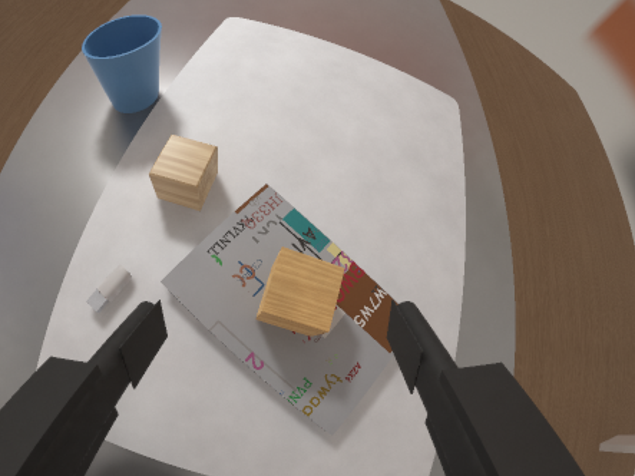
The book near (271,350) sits 245 mm from the camera.
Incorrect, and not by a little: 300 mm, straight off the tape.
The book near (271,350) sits 300 mm from the camera.
